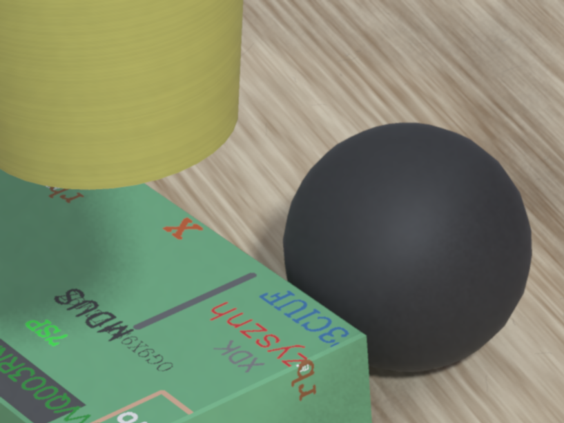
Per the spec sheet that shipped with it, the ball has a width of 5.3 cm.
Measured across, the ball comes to 5.3 cm.
